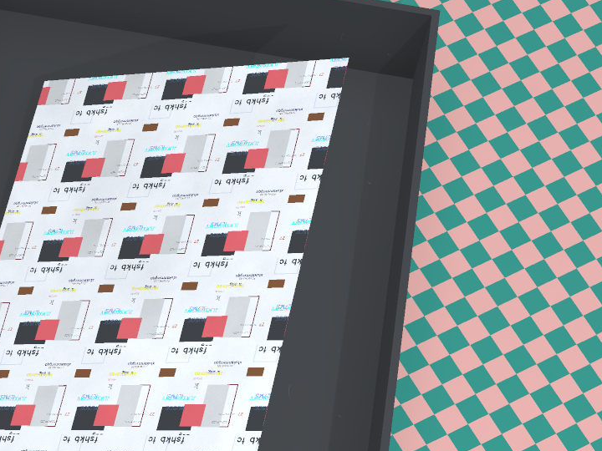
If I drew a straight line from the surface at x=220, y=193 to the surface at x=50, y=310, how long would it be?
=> 0.12 m
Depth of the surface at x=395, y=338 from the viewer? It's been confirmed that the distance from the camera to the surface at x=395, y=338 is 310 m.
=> Roughly 1.4 m. The 310 m figure must have the wrong number or unit.
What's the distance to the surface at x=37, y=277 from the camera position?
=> 1.44 m
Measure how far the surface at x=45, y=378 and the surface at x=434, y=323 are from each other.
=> 0.25 m
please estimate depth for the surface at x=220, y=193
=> 1.42 m
